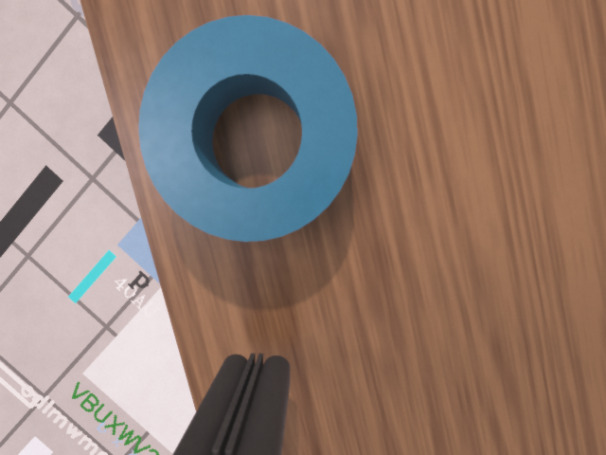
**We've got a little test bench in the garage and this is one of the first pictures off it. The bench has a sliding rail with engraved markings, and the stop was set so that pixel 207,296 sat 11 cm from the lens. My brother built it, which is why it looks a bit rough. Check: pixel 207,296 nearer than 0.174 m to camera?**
yes

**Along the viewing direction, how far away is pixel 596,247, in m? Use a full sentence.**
Pixel 596,247 has a depth from the camera of 0.102 m.

